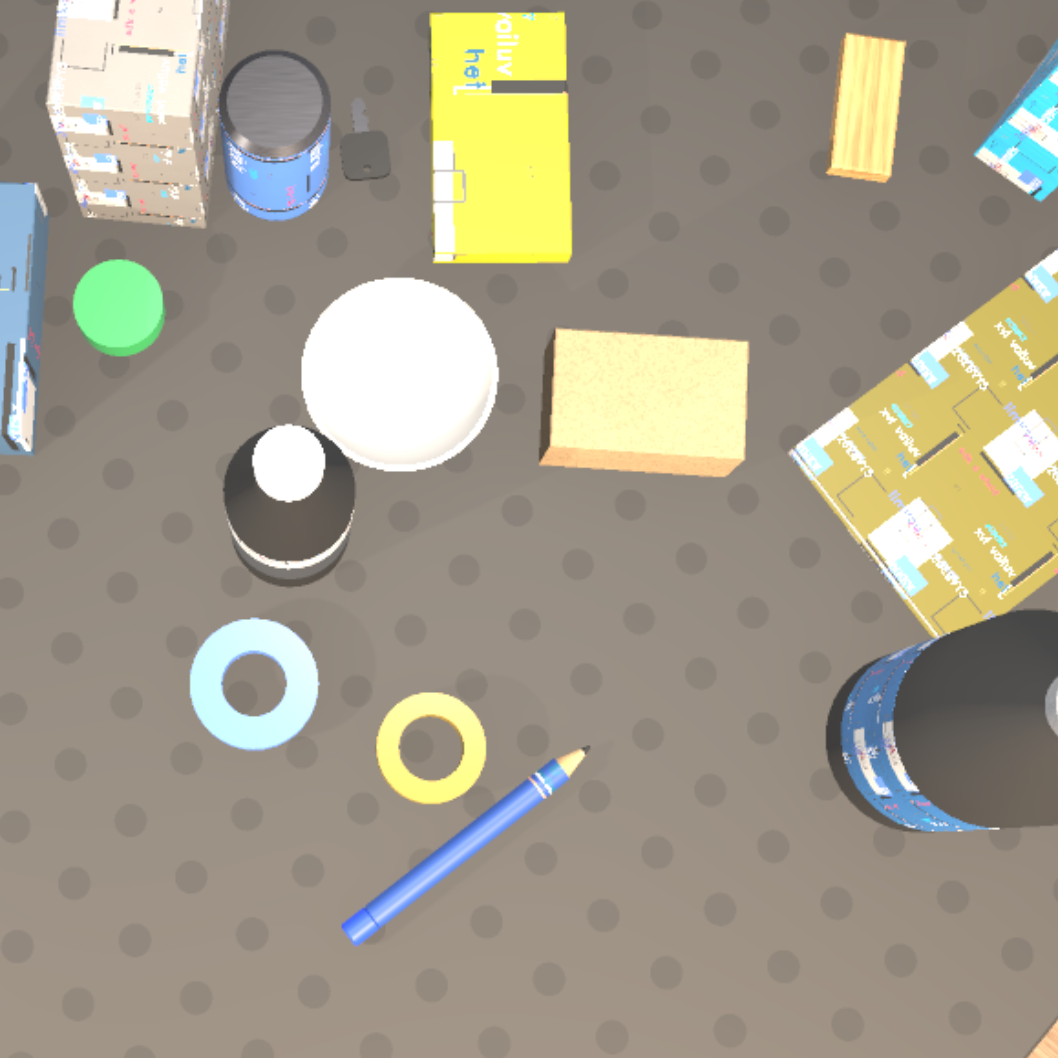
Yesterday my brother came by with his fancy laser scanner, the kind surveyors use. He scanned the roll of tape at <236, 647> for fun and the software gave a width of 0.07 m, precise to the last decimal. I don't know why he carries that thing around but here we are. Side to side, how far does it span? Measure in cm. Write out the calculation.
Real span ≈ 7.0 cm (as stated)
So the width is 7.0 cm.
